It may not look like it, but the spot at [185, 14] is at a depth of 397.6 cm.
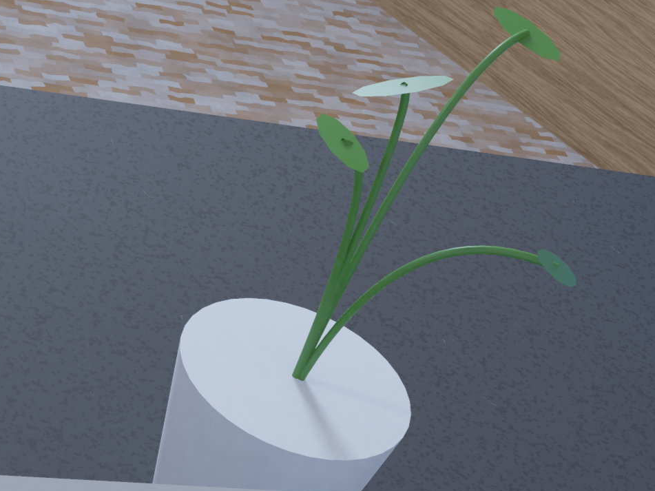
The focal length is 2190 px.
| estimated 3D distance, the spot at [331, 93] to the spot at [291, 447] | 277.5 cm |
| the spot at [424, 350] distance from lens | 153.6 cm |
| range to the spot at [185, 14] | 397.6 cm |
